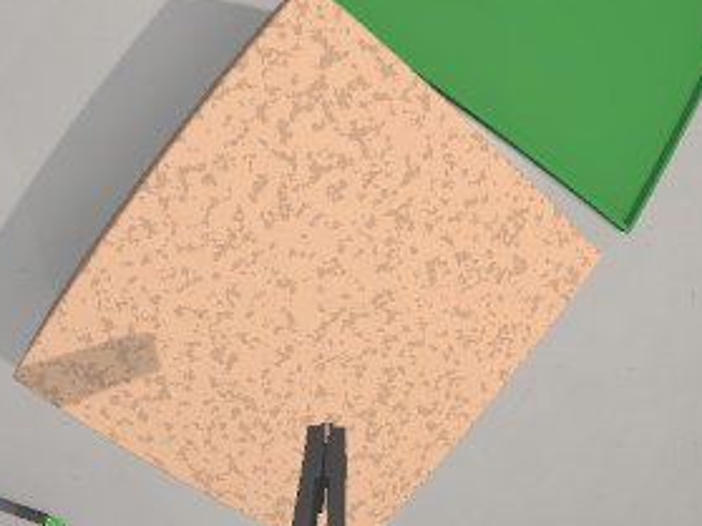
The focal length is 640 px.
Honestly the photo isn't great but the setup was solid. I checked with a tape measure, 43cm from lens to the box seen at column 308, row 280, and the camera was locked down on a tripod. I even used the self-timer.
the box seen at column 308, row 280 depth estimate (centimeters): 43
